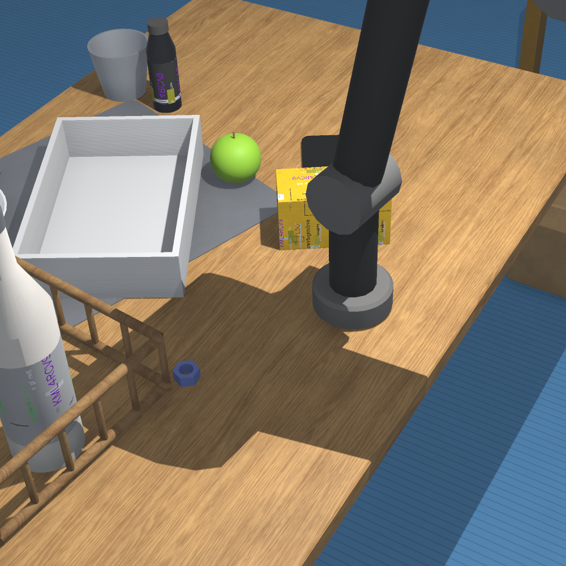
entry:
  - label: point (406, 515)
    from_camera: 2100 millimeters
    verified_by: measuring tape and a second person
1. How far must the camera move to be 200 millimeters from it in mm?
It works out to 1900 millimeters.
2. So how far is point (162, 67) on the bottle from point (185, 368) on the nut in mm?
I get 624 millimeters.
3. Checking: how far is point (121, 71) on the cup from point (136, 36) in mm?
It comes to 90 millimeters.
